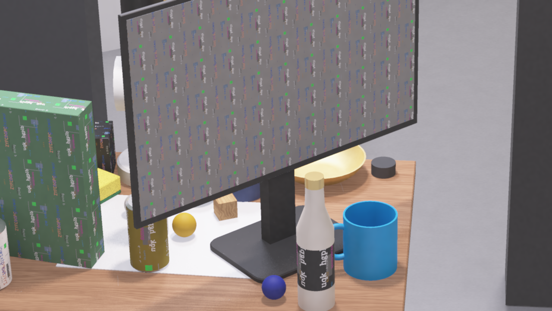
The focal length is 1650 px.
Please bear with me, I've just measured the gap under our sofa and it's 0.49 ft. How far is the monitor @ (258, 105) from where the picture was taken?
8.7 ft.

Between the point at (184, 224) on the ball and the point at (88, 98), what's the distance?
6.1 ft.

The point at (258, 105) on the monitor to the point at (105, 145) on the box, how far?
1.5 ft.

